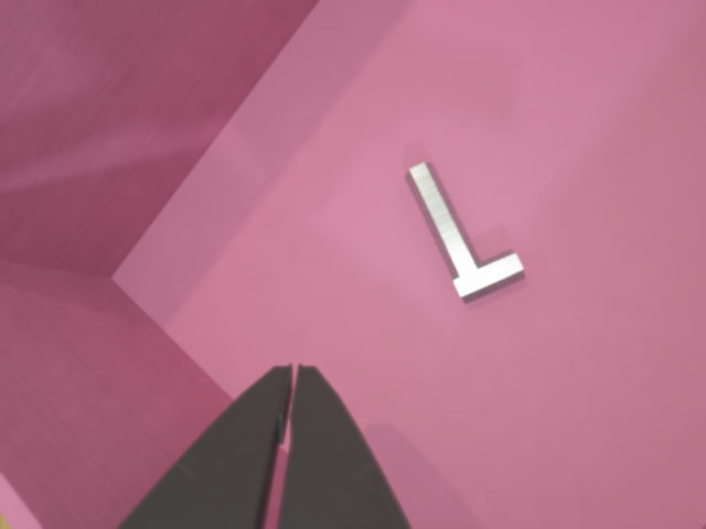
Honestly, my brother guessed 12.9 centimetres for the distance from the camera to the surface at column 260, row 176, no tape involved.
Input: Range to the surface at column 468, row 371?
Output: 13.8 centimetres
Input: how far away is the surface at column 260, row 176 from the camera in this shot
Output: 16.5 centimetres
